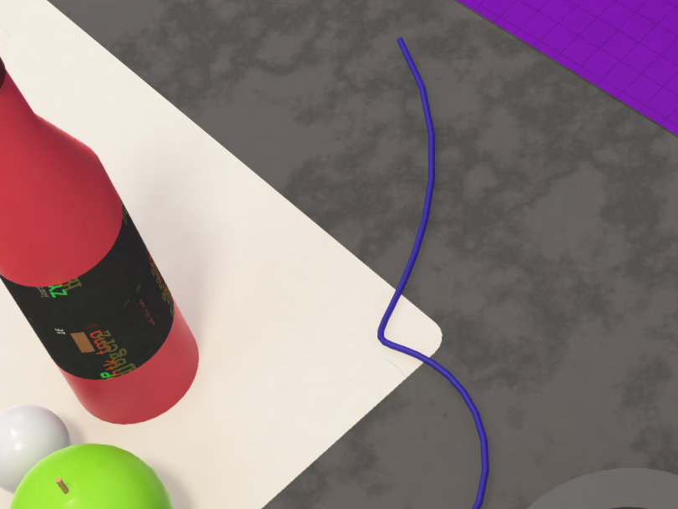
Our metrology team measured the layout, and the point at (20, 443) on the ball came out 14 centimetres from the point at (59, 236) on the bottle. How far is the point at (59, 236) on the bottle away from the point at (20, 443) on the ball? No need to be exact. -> 14 centimetres
